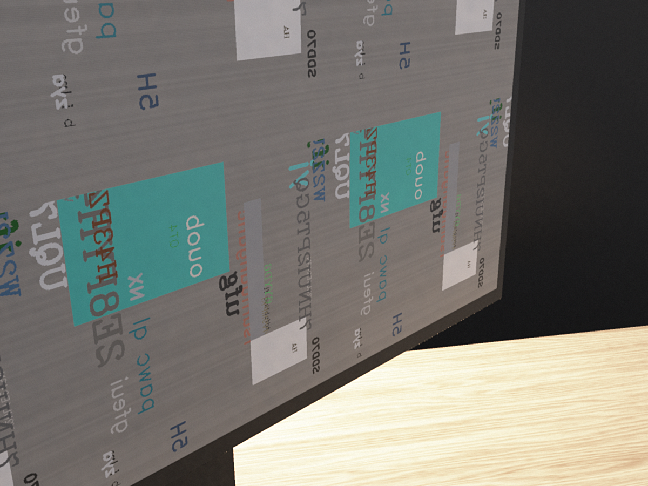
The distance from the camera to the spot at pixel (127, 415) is 33.7 cm.
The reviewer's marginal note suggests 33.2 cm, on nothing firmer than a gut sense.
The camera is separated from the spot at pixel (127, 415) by 33.7 cm.
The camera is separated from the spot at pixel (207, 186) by 33.9 cm.
